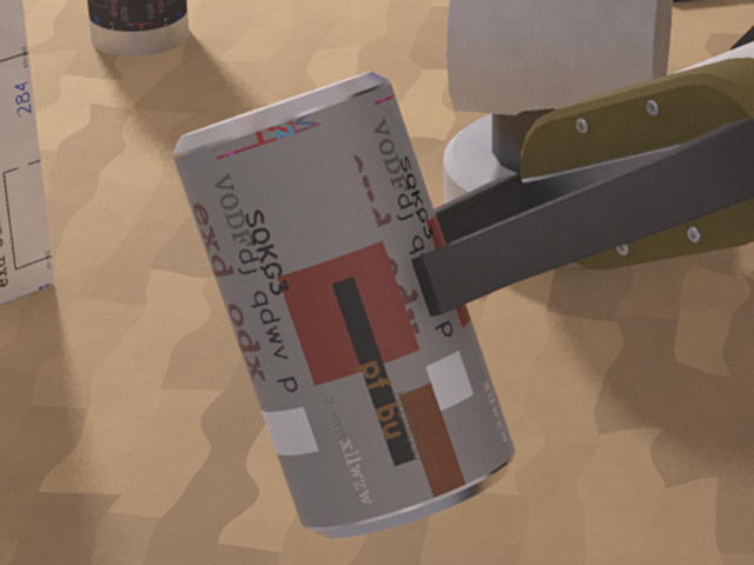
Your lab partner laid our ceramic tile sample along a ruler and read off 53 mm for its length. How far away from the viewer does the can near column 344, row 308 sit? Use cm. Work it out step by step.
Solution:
Actual span ≈ 5.6 cm
Edges: (239, 347), (418, 286)
Apparent span = √((418 - 239)² + (347 - 286)²) = 189 px
Focal length ≈ 2320 px
Distance = focal length × actual span / apparent span = 2320 × 5.6 / 189 = 68.7 cm
